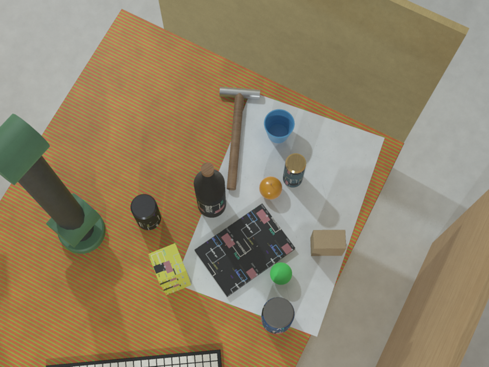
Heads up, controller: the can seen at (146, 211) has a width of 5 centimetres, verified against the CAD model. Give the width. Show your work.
True size = 5.0 cm, as given
There's nothing to calculate: the width is 5.0 cm.
